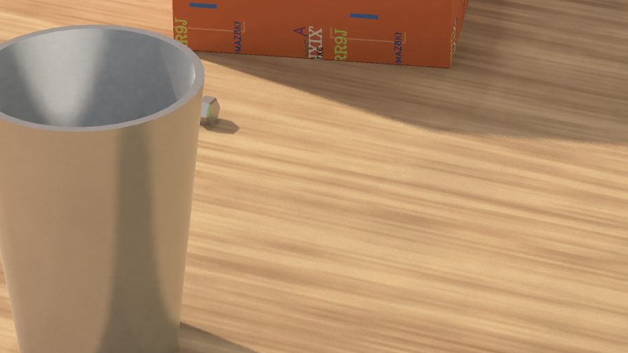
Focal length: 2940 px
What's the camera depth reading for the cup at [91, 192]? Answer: 902 mm.
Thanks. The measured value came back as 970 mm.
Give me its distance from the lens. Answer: 970 mm.
